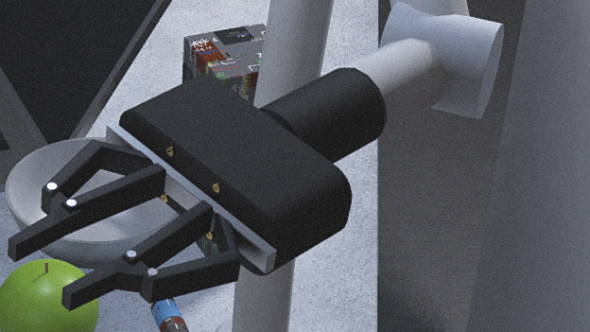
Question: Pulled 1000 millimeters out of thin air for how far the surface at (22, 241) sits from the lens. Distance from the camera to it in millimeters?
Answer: 732

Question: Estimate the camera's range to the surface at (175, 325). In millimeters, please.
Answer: 1227

